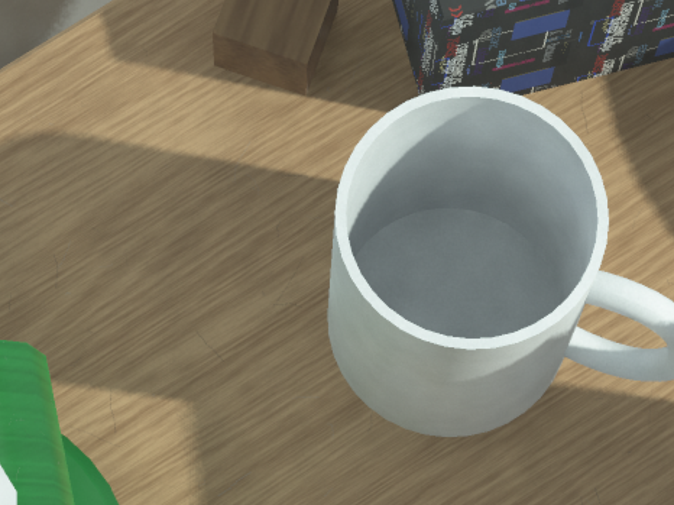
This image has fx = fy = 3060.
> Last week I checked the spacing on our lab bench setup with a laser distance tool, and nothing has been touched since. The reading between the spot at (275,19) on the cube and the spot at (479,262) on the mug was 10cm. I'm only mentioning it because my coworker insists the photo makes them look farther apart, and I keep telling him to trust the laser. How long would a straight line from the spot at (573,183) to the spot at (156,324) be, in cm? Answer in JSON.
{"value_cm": 15}
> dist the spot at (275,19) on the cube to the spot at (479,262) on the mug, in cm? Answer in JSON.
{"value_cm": 10}
